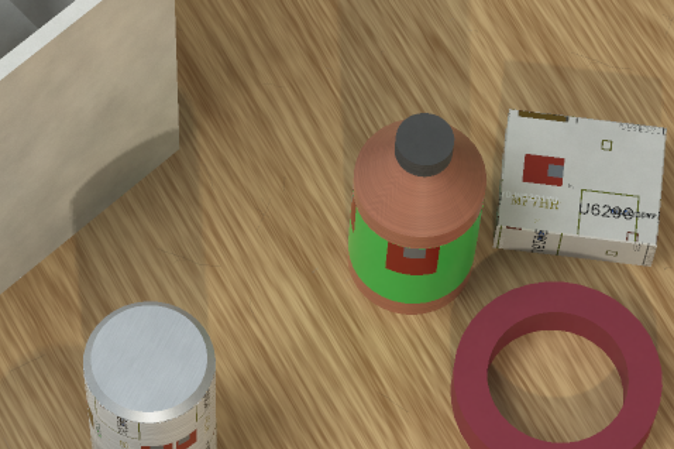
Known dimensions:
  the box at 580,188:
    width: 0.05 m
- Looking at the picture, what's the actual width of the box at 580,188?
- 0.05 m
